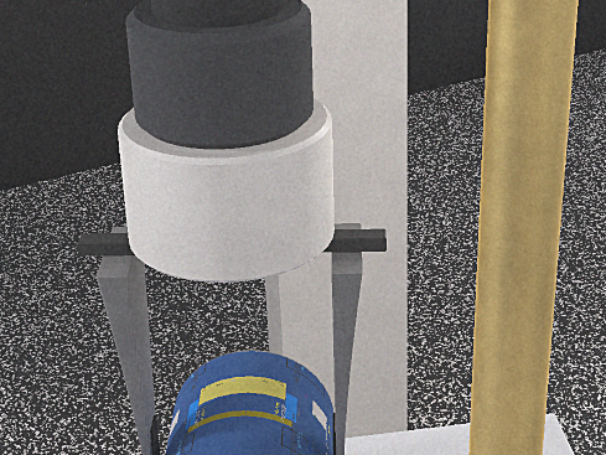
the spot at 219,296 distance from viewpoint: 111 inches.
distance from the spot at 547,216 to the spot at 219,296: 87 inches.
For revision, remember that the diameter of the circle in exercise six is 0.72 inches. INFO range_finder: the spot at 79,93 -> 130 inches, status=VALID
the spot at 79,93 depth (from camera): 130 inches.
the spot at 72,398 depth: 100 inches.
